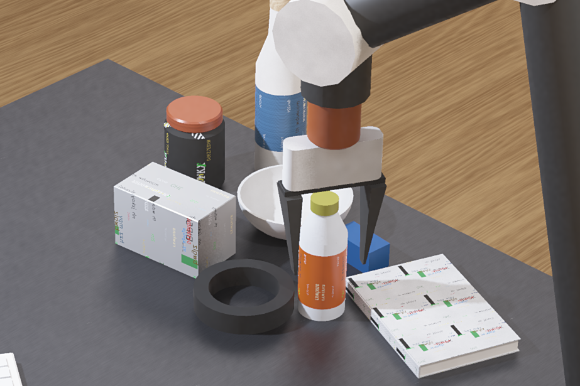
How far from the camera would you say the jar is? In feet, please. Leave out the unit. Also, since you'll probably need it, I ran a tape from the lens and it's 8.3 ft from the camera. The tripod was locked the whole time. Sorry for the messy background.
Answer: 8.3
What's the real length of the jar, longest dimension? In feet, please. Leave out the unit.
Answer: 0.3
